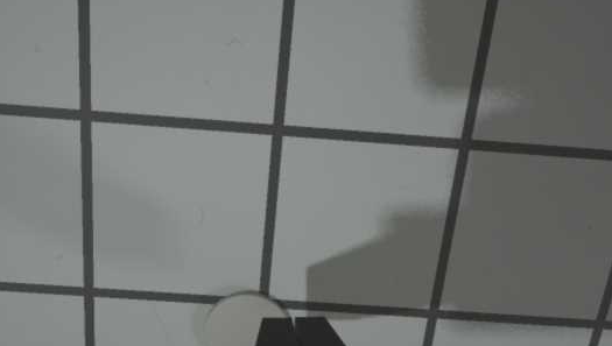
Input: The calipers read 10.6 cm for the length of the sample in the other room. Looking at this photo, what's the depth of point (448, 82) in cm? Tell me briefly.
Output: 9.9 centimetres or so.
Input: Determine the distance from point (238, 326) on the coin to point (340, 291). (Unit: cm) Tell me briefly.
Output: 3.2 centimetres or so.
